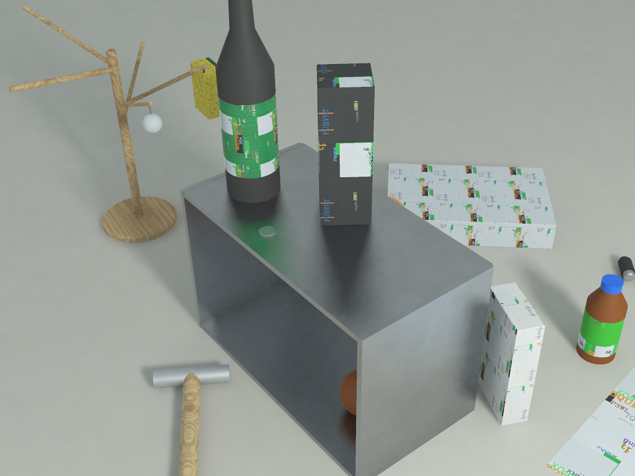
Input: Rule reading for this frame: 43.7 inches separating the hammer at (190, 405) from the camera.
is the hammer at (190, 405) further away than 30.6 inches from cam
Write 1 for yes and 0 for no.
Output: 1
